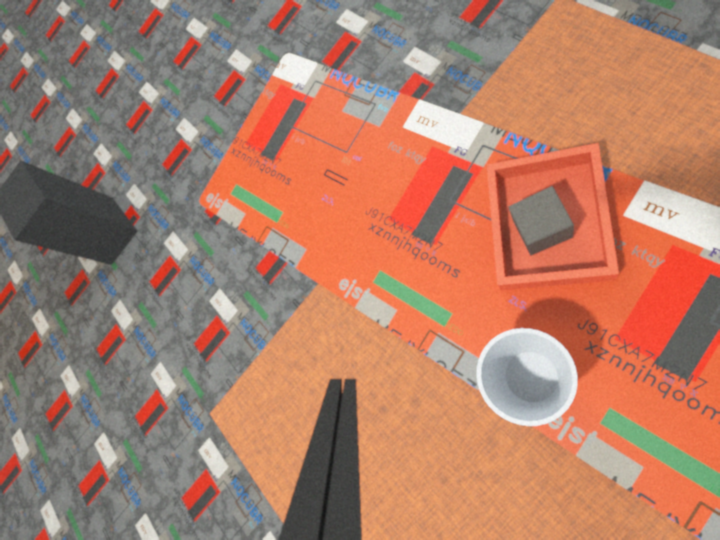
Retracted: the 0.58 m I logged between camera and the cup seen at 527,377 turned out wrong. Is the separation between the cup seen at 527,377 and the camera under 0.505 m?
Yep.
